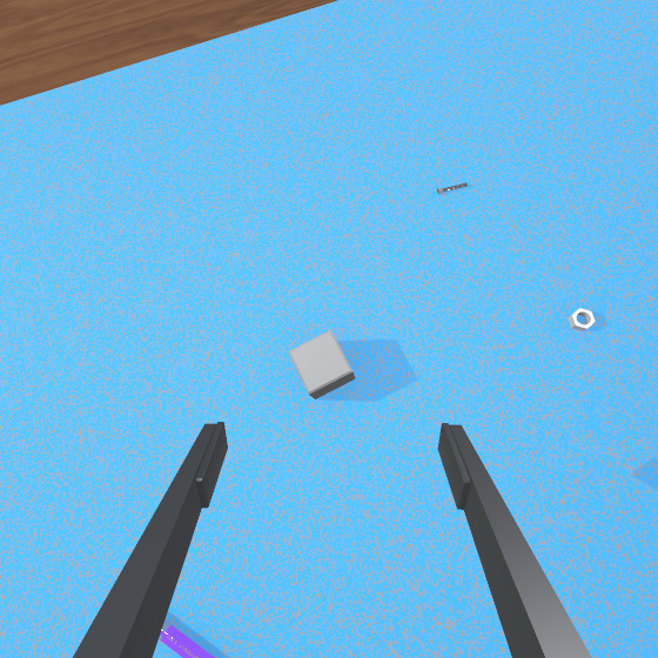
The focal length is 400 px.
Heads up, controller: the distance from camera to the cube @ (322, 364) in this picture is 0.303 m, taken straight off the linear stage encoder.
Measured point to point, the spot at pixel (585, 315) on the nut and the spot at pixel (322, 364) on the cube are 0.216 m apart.
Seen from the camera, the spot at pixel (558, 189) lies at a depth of 0.361 m.
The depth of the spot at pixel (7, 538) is 0.332 m.
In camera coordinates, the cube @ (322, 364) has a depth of 0.303 m.
